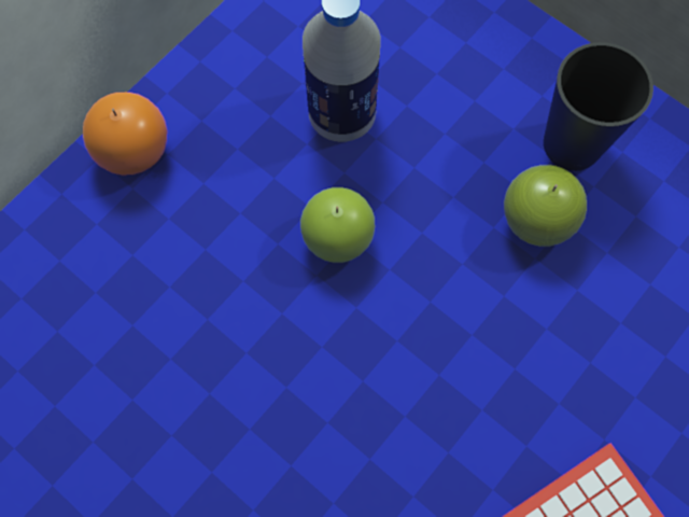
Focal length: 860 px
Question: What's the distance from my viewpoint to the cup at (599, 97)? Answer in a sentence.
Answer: The distance between the lens and the cup at (599, 97) is 807 millimetres.

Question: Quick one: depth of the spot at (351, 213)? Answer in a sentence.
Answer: The z-distance from the camera to the spot at (351, 213) is 752 millimetres.

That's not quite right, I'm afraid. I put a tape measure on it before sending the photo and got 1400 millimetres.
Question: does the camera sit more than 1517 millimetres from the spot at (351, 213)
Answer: No.

